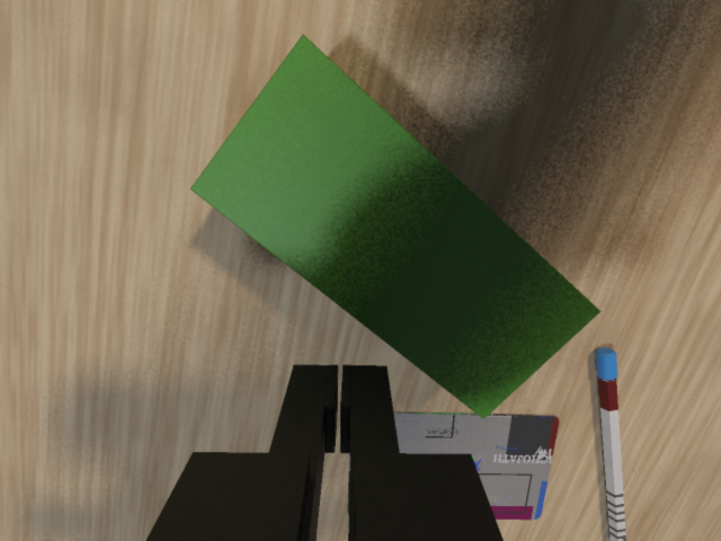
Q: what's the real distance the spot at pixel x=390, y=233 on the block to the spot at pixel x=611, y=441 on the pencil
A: about 5.3 inches
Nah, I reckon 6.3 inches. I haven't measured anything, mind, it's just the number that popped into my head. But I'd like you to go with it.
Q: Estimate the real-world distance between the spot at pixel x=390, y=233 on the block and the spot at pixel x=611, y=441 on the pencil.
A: about 5.3 inches
